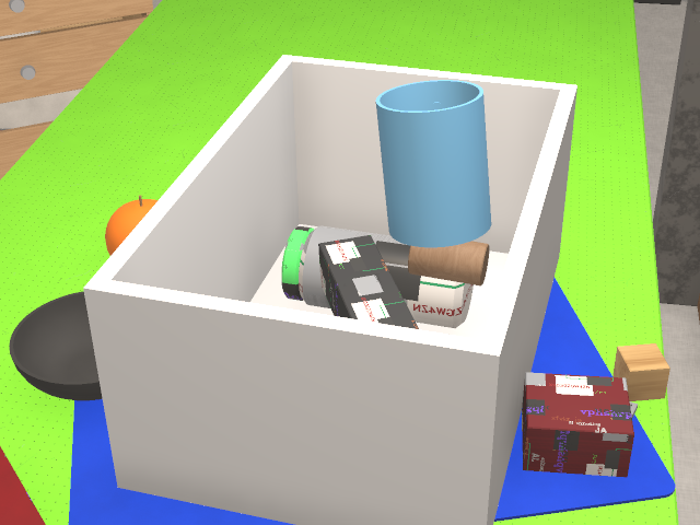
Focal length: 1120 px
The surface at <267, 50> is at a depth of 1452 millimeters.
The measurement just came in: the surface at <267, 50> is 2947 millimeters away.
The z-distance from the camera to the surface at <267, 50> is 2947 millimeters.
